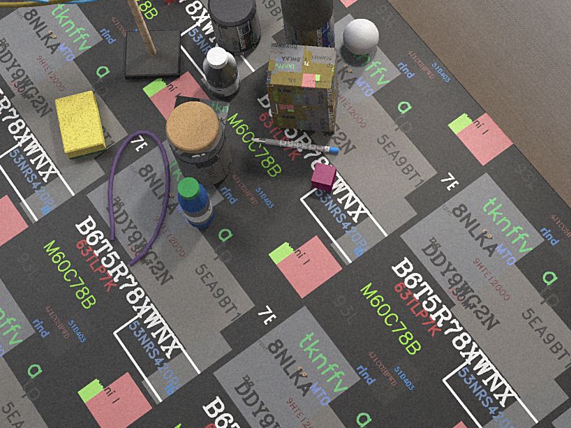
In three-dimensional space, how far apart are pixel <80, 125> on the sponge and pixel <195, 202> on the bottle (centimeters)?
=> 26
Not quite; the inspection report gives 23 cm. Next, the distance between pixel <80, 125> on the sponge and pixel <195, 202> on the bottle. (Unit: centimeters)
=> 23
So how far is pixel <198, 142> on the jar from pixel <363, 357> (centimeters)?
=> 35
